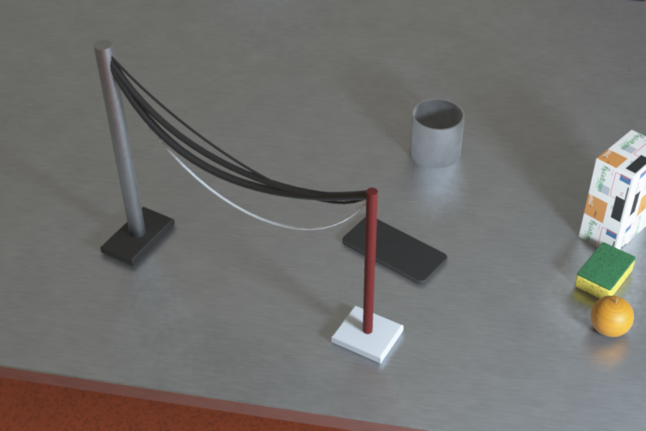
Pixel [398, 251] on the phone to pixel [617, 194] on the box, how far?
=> 0.35 m.
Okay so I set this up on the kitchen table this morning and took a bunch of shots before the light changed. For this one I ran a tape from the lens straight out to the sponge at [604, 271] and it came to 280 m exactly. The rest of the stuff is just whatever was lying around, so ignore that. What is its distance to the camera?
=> About 1.53 m, going by the photo. Is 280 m a typo?
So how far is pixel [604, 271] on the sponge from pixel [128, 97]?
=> 0.76 m.
